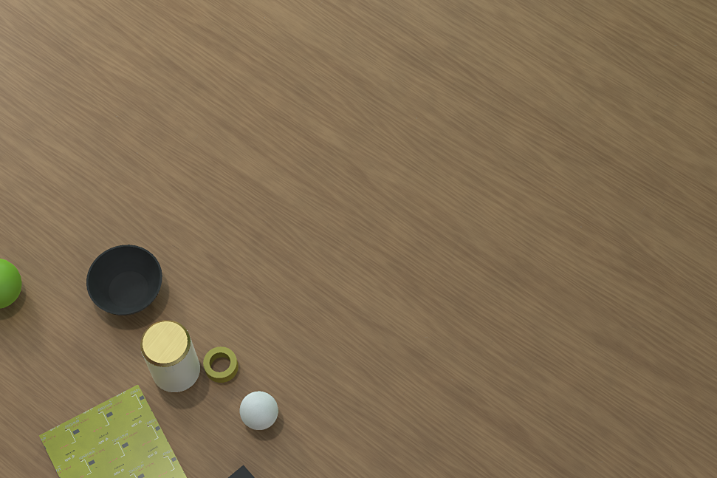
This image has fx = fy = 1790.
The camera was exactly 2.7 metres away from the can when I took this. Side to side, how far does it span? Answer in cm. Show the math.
Depth = 270.0 cm (your figure)
Edges: (147, 365), (193, 347)
Apparent size = sqrt((193 - 147)^2 + (365 - 347)^2) = 49 px
Real size = depth * apparent size / focal length = 270.0 * 49 / 1790 = 7.4 cm
